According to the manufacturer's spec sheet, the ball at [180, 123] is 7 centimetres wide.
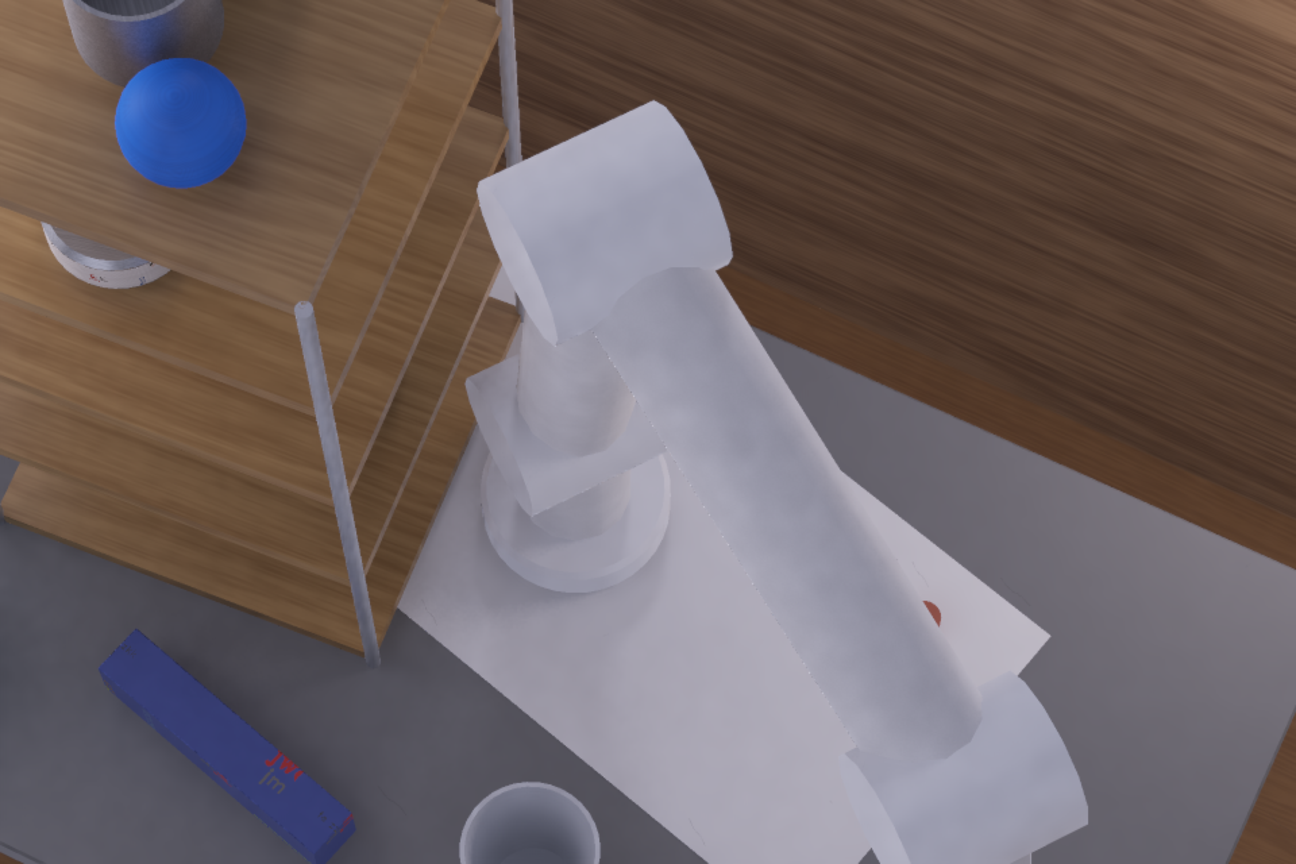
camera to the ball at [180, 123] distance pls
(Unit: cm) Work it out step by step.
Physical size = 7.0 cm (given)
Opposite edges: (134, 77), (226, 168)
Size in the image = √((226 - 134)² + (168 - 77)²) = 129 px
Focal length ≈ 4030 px
Depth = focal length × physical size / size in the image = 4030 × 7.0 / 129 = 218.7 cm
